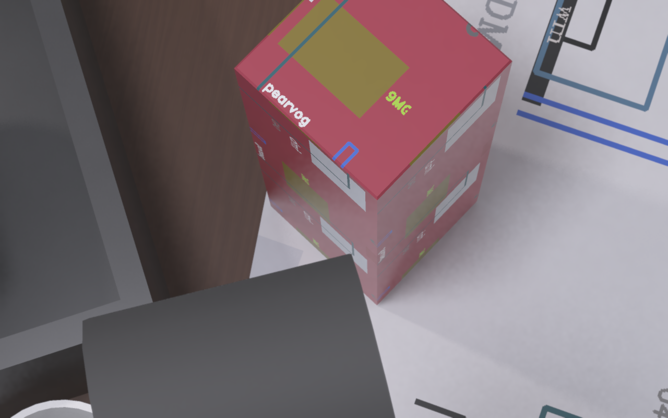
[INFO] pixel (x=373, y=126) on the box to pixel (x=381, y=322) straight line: 22.1 centimeters.
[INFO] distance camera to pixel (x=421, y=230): 73.6 centimeters.
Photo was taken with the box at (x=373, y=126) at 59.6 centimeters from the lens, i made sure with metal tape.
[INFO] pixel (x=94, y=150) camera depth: 69.8 centimeters.
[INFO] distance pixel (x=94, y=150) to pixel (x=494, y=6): 23.7 centimeters.
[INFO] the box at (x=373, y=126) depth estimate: 59.6 centimeters.
